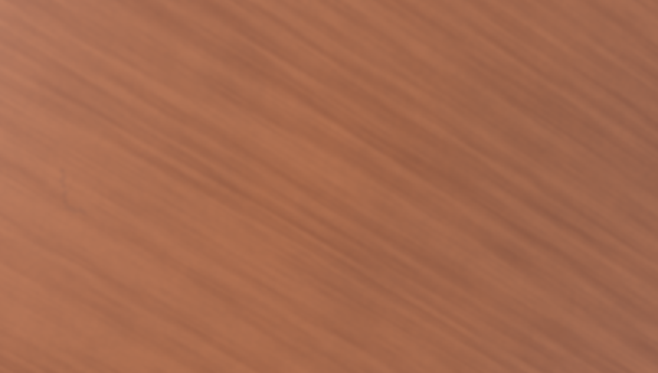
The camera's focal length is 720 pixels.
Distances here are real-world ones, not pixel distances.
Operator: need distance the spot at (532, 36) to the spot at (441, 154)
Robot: Somewhere around 0.018 m.
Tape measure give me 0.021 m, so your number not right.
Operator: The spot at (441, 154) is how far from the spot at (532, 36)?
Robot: Straight line: 0.021 m.
